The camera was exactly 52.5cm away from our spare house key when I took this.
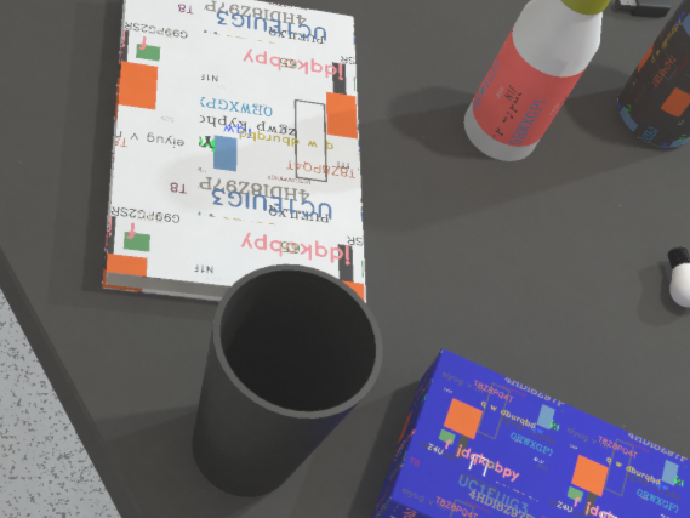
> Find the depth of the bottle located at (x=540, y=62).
76.4cm
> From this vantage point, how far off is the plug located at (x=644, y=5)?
92.4cm
